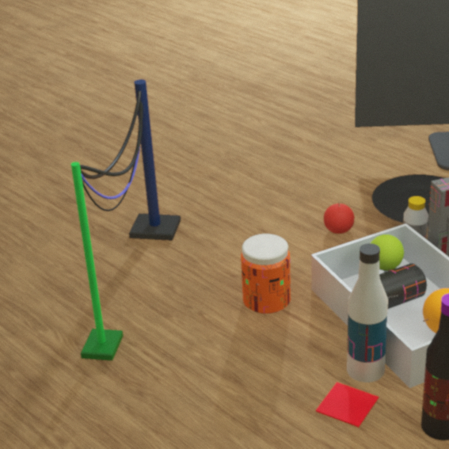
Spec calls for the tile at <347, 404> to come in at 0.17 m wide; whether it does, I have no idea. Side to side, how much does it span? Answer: Just about 0.07 m.
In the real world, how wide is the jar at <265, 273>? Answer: Just about 0.08 m.
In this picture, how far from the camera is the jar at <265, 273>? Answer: Depth: 1.61 m.
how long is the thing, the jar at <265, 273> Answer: Probably 0.13 m.
